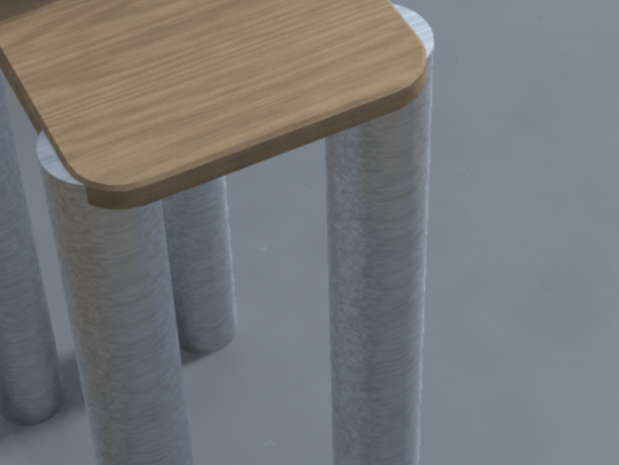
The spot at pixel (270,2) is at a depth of 44 centimetres.
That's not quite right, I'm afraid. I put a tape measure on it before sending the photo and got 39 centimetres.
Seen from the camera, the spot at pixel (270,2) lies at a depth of 39 centimetres.
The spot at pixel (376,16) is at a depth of 38.6 centimetres.
